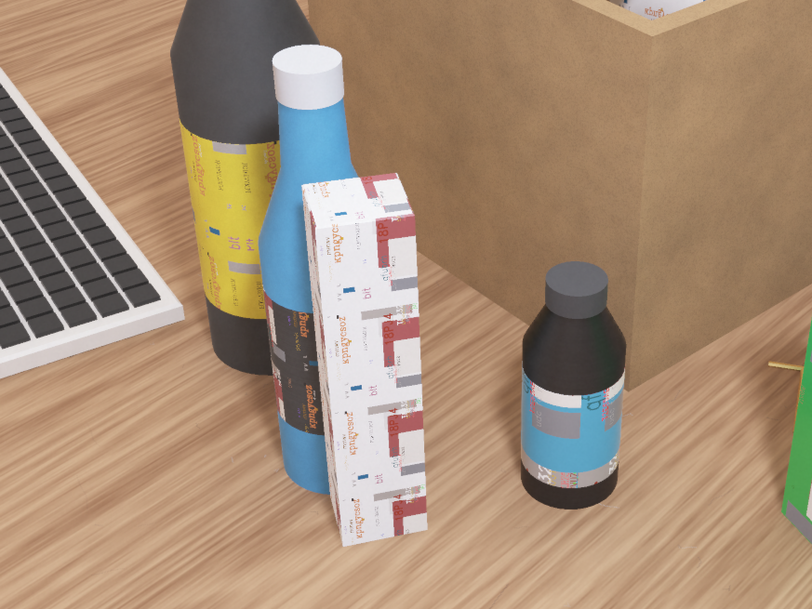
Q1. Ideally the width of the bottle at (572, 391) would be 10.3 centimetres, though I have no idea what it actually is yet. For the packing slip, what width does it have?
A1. 5 centimetres

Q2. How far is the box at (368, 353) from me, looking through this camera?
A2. 62.5 centimetres

